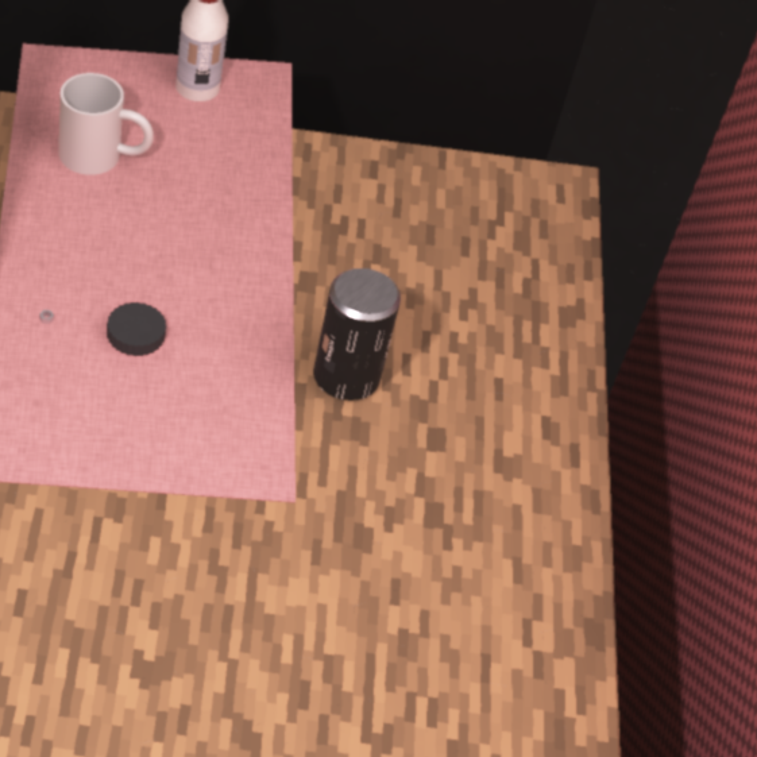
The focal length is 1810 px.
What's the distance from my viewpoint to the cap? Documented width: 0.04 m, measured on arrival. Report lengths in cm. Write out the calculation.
Real size = 4.0 cm, as given
Endpoints: (107, 329), (165, 329)
Apparent size = 165 - 107 = 58 px
Distance from the camera = focal length · real size / apparent size = 1810 · 4.0 / 58 = 124.8 cm
